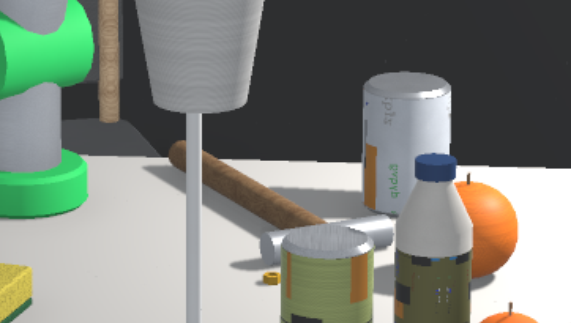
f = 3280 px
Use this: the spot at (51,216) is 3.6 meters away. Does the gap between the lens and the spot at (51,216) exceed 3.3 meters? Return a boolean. true
